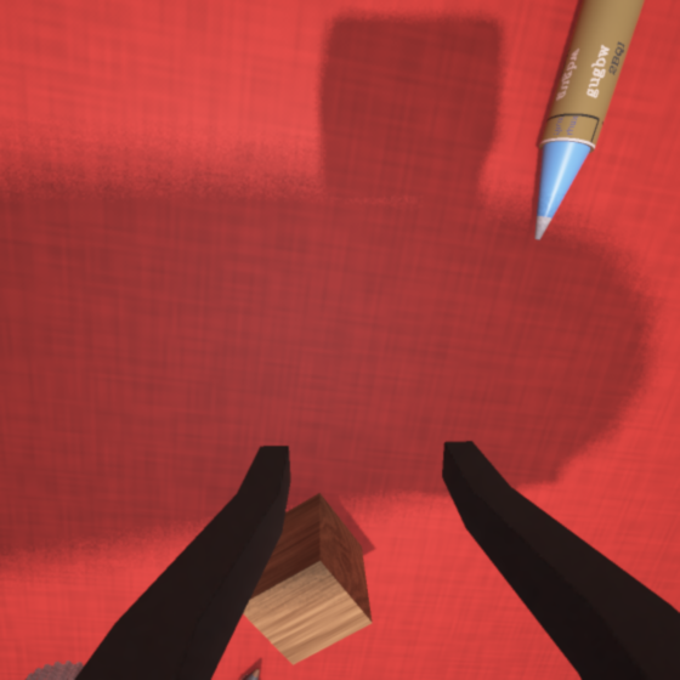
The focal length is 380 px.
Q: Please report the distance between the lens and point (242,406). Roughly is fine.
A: about 14cm
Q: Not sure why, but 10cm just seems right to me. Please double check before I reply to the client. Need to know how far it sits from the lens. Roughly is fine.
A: about 14cm
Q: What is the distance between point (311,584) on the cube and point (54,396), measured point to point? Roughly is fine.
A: about 11cm
